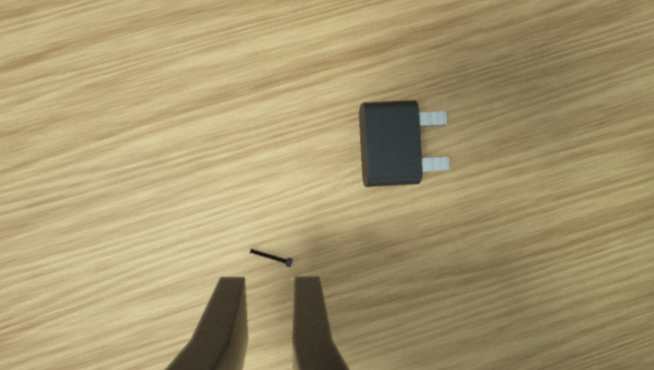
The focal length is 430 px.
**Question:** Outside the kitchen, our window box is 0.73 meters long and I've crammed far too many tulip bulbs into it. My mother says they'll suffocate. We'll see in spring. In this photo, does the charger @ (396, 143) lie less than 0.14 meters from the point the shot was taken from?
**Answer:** Nope

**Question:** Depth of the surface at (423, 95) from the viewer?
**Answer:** 0.22 meters

